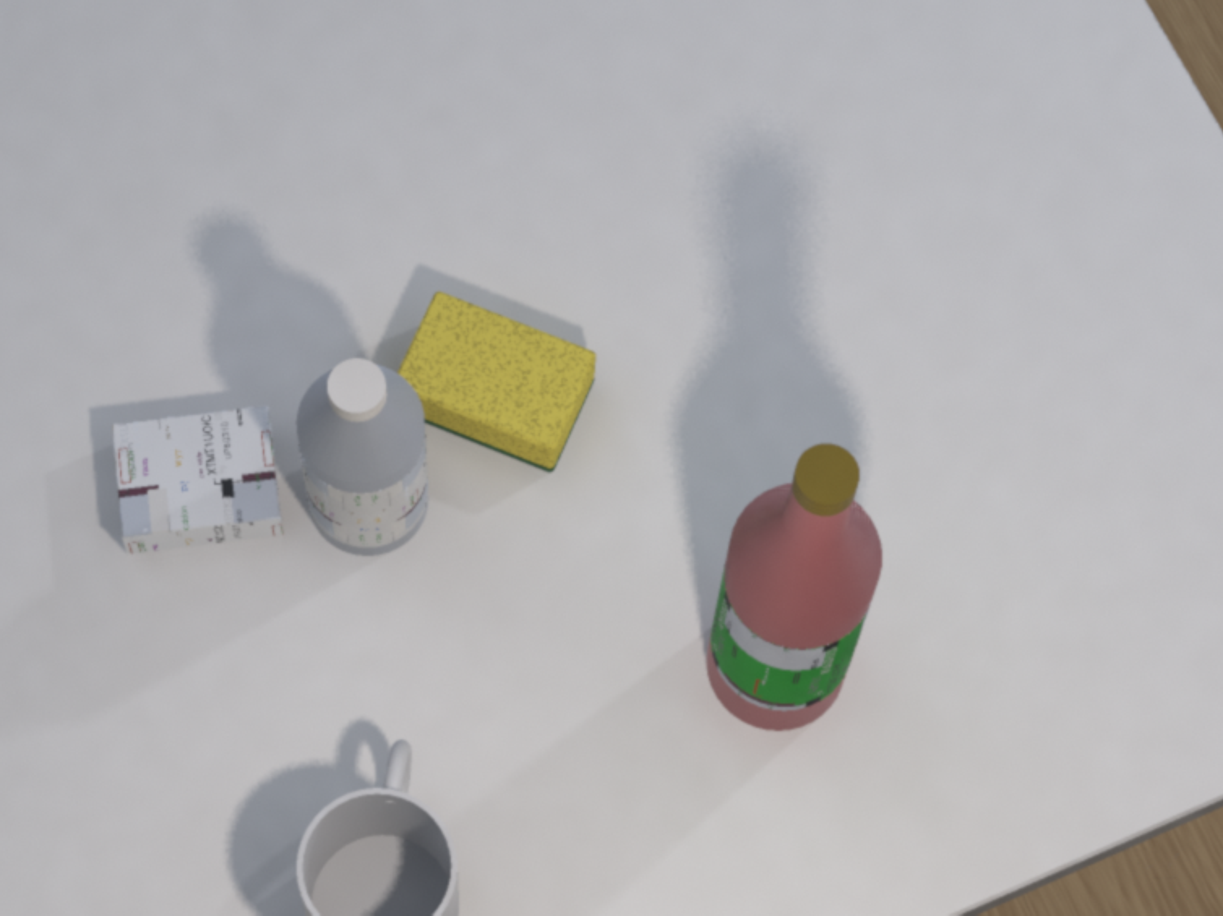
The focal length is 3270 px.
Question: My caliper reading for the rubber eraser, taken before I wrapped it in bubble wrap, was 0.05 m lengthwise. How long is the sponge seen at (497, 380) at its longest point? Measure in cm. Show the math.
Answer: Distance ≈ 181.5 cm
Opposite edges: (409, 347), (577, 414)
Size in the image = √((577 - 409)² + (414 - 347)²) = 181 px
True size = distance · size in the image / focal length = 181.5 · 181 / 3270 = 10.0 cm
